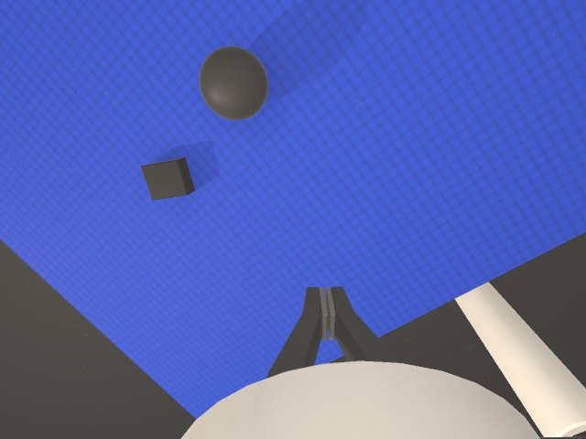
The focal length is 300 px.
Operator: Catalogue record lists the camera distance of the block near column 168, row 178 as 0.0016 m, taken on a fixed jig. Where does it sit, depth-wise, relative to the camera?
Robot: 0.0016 m can't be right. It looks like about 0.349 m.
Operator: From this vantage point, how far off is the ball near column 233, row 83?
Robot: 0.264 m.
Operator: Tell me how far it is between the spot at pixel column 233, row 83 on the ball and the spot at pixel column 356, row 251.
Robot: 0.235 m.
